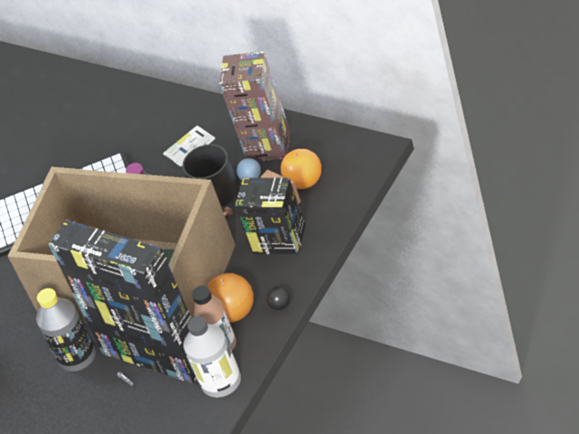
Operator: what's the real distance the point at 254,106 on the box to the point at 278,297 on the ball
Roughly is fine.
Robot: 0.4 metres.
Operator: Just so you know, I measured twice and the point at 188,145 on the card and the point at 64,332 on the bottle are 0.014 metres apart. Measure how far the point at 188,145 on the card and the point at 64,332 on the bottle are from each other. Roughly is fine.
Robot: It looks closer to 0.5 metres, so I'd double-check that 0.014 metres.
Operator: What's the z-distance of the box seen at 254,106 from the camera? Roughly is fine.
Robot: 3.3 metres.
